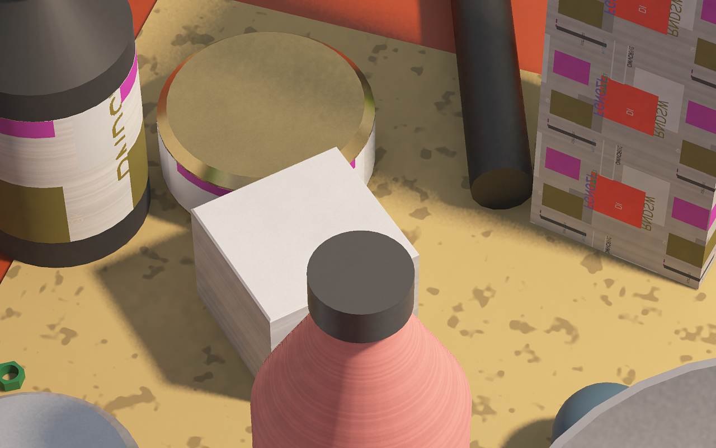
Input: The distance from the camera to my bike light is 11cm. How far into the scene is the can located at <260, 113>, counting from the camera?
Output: Roughly 94.3cm
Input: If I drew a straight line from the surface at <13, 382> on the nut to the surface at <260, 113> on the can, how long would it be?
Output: Roughly 14.2cm
